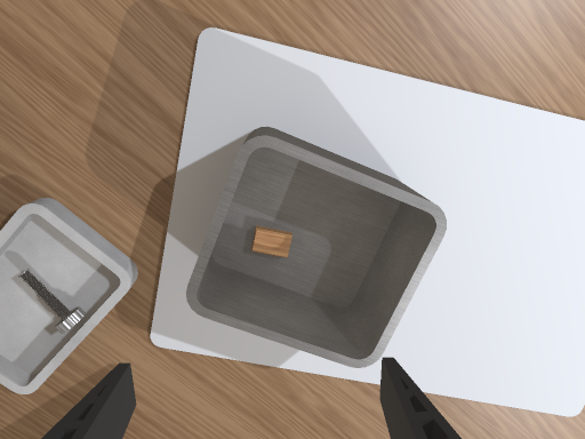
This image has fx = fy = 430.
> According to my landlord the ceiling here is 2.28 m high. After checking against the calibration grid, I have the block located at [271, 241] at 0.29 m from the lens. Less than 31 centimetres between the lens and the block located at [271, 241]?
Yes
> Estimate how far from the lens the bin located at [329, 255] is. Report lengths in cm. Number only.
30.4
